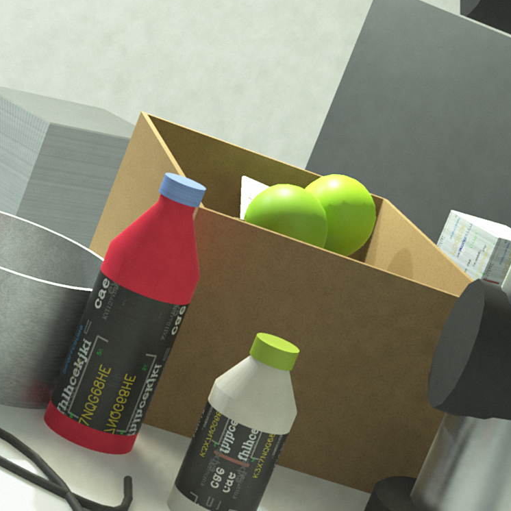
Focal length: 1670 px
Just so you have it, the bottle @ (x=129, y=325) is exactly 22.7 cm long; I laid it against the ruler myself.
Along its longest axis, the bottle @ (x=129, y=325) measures 22.7 cm.
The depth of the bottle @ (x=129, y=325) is 130.1 cm.
